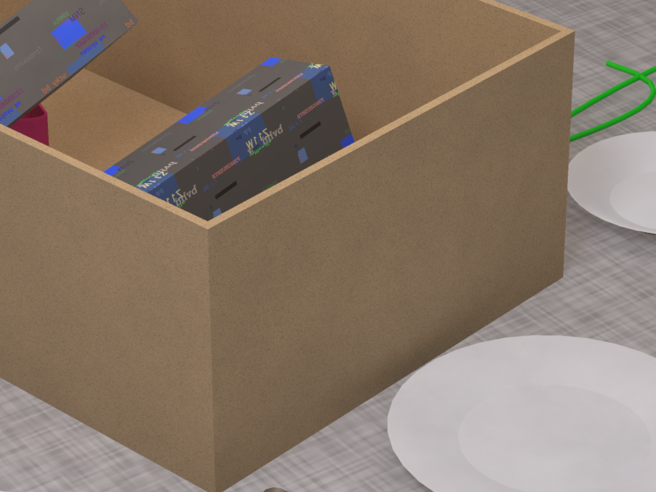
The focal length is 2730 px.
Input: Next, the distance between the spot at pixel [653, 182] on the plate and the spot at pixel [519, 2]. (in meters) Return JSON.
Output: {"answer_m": 0.37}
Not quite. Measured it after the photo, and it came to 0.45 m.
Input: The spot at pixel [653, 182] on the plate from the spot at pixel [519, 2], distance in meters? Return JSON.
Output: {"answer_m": 0.45}
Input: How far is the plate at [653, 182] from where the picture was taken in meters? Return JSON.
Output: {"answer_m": 2.81}
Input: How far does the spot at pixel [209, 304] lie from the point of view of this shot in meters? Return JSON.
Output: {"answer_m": 2.25}
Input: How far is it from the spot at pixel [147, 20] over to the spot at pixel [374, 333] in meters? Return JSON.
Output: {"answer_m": 0.62}
